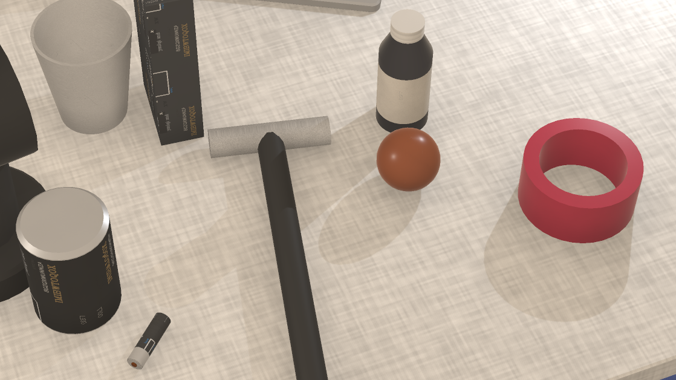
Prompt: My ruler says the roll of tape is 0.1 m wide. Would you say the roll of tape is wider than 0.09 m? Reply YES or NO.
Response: YES

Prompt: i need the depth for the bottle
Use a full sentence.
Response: The distance from the camera to the bottle is 1.33 m.

